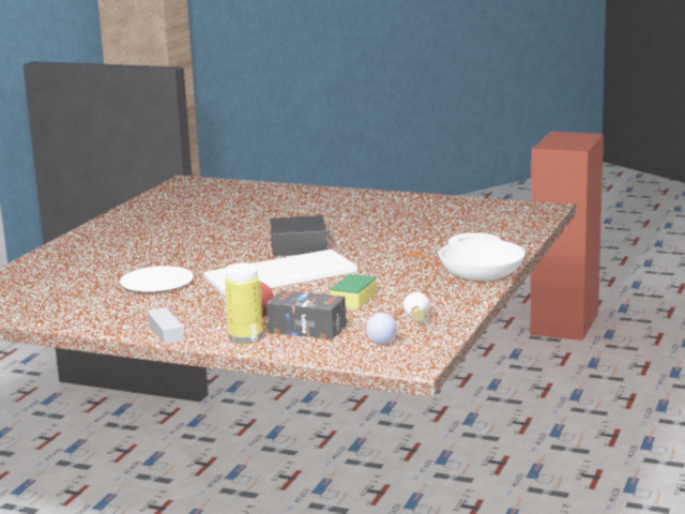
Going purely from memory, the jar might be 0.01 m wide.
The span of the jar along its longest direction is 0.15 m.
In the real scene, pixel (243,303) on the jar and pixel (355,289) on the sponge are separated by 0.28 m, point to point.
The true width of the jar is 0.06 m.
